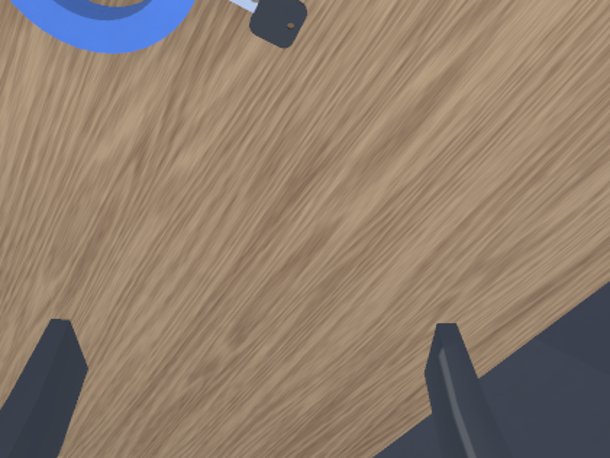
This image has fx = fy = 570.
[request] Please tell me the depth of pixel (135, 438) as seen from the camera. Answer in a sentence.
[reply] Pixel (135, 438) sits about 0.583 metres away.
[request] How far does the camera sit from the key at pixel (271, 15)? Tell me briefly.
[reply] 0.321 metres from the camera.
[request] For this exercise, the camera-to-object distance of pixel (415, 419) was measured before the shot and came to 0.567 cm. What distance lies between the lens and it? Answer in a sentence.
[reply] I think there's been a mix-up: it looks like 0.567 metres, not 0.567 cm.
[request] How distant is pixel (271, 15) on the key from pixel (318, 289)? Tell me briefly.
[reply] Close to 0.217 metres.
